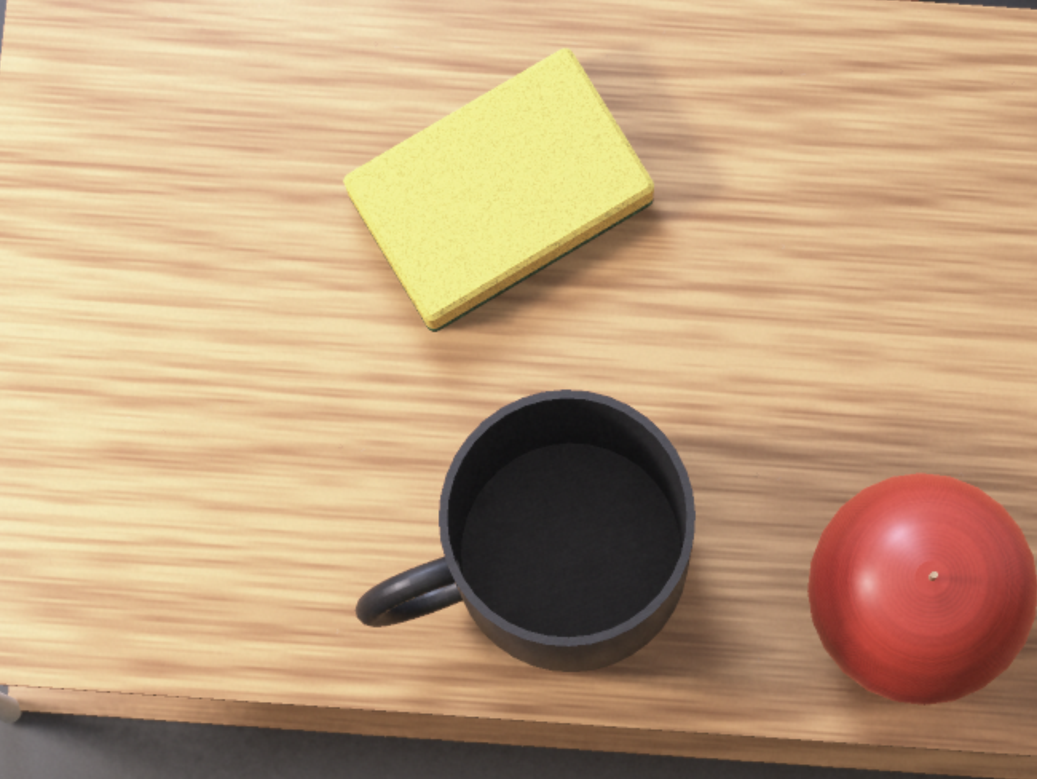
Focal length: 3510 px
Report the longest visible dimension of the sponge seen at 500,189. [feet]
0.3
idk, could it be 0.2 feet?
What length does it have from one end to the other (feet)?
0.3
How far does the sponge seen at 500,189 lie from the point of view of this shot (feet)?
4.3
